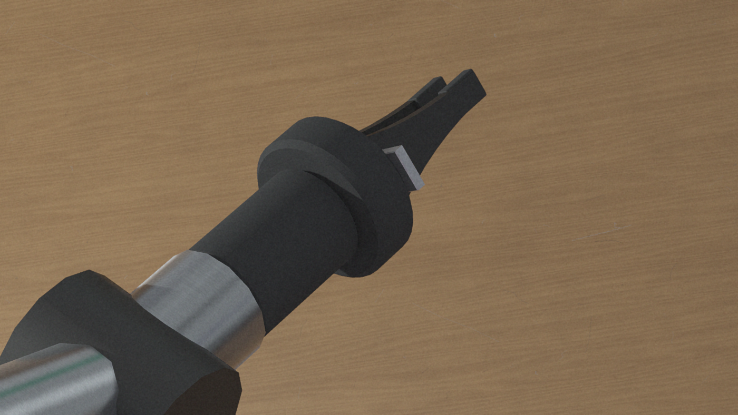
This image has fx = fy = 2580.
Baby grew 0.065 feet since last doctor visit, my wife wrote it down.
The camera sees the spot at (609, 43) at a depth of 7.4 feet.
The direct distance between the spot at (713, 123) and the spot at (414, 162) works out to 3.2 feet.
